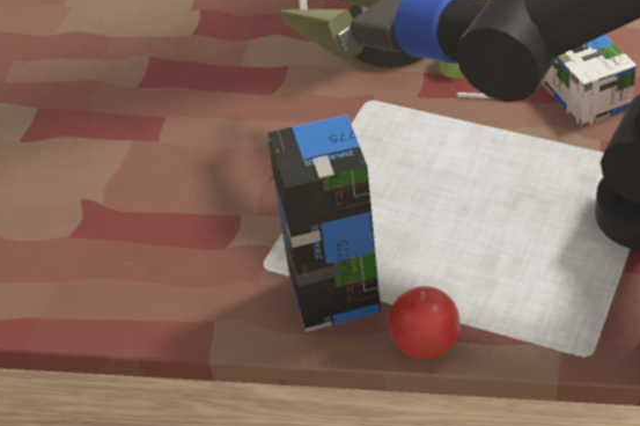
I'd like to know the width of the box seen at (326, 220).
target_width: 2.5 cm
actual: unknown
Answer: Around 7.9 cm
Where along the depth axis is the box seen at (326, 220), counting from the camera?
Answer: Around 109.4 cm
